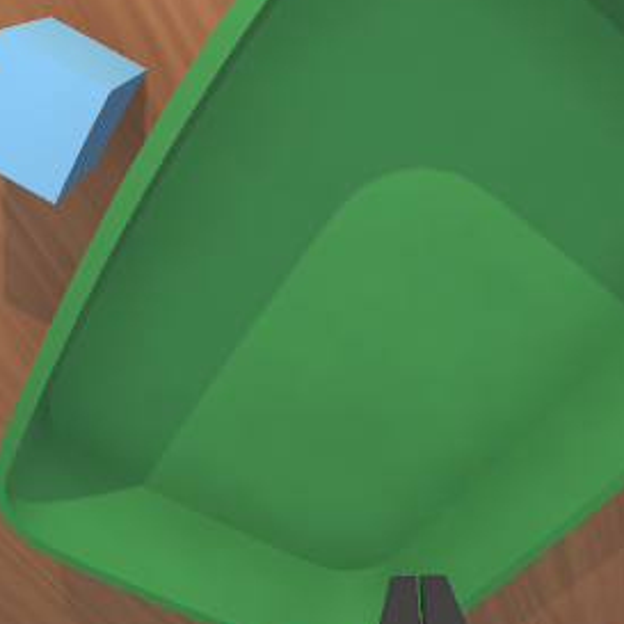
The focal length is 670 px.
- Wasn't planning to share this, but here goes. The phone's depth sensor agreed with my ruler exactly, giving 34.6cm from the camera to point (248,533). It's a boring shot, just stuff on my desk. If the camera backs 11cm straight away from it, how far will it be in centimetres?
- 45.6cm
